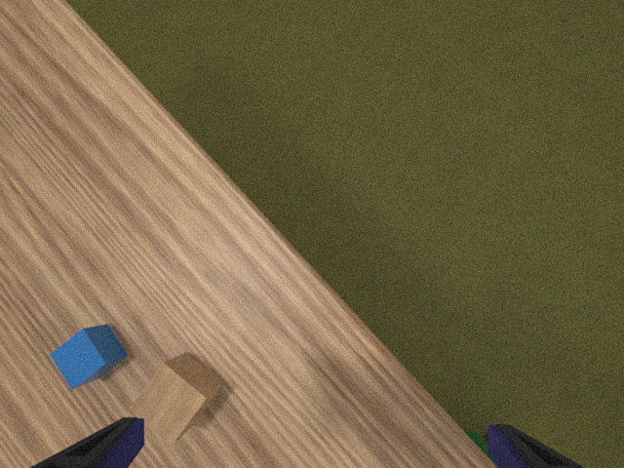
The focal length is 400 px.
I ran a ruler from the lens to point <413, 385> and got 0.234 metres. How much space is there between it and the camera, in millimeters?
234mm

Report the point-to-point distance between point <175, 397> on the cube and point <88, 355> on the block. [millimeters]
~58mm

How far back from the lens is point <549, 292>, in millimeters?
~1079mm

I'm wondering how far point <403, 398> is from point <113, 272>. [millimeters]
~193mm

